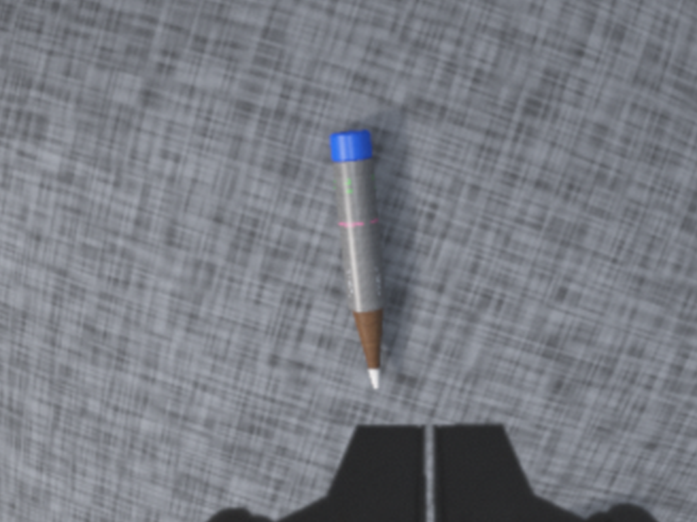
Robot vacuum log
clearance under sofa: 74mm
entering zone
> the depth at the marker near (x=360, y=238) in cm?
31.2 cm
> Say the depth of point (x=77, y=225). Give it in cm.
34 cm
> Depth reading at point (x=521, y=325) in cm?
33.6 cm
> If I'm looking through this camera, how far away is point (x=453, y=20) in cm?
30.2 cm
